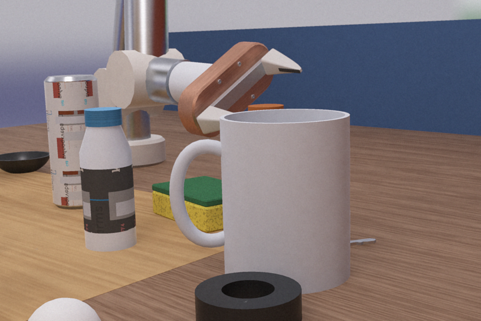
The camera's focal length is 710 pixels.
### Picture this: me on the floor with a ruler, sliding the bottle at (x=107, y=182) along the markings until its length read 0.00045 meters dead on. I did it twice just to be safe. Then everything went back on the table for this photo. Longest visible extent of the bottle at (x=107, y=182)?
I think there's been a mix-up: it looks like 0.116 meters, not 0.00045 meters.

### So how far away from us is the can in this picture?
0.7 meters

